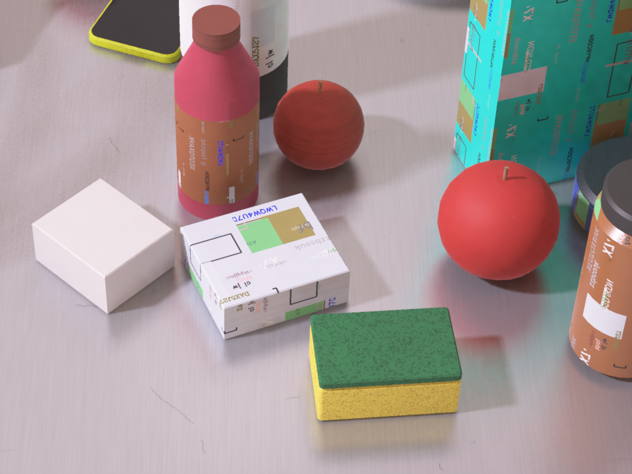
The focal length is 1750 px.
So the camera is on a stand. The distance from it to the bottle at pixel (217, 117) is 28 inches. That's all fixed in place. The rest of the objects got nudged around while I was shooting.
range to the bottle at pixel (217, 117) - 28 inches
